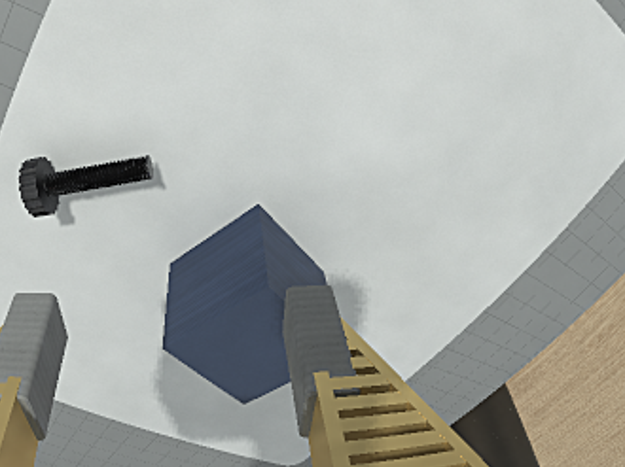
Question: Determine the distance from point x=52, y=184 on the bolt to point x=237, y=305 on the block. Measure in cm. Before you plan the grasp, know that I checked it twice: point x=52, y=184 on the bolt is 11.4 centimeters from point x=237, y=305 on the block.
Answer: It's 11.4 centimeters, as stated.

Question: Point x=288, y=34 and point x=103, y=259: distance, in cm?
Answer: It comes to 17.5 centimeters.

